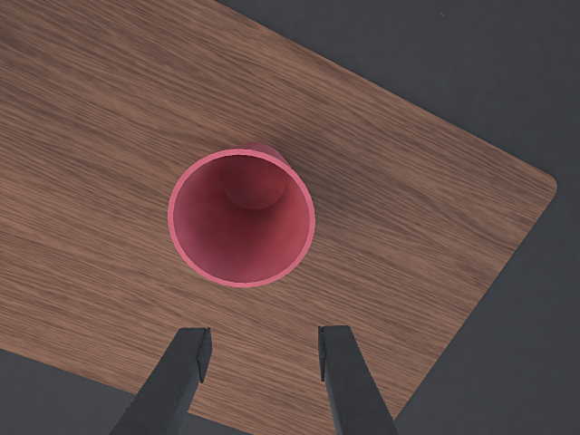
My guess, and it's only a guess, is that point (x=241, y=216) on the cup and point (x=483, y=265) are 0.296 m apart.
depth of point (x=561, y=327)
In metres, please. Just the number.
0.377
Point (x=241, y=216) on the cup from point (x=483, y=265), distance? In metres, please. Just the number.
0.217
